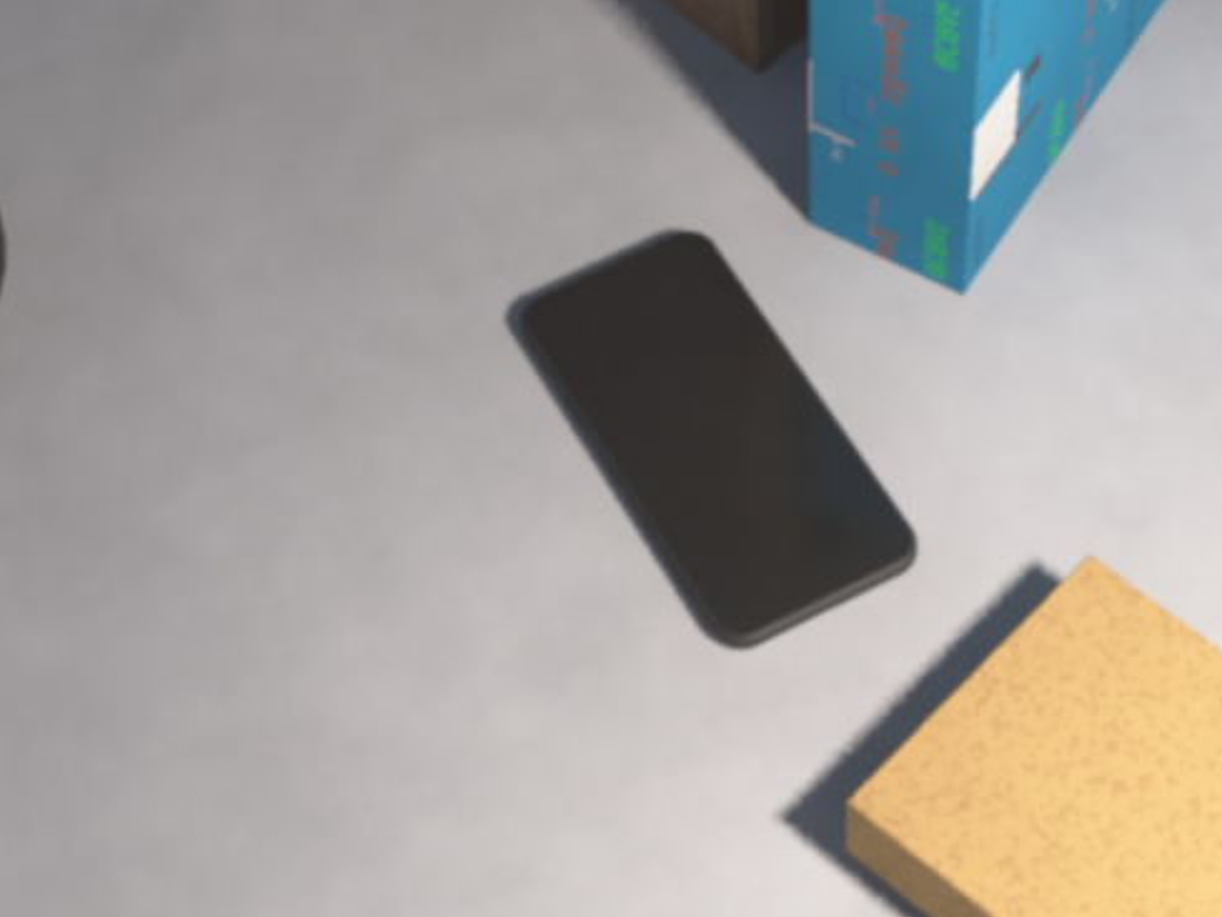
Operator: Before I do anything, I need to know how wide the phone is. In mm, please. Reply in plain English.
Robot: Close to 74 mm.
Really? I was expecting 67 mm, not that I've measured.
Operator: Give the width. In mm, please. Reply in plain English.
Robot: Maybe 74 mm.
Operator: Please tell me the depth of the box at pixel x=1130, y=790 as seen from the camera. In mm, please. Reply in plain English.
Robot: Depth: 1012 mm.
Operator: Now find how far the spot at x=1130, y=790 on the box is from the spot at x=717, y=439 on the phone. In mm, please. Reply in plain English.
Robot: They're about 192 mm apart.
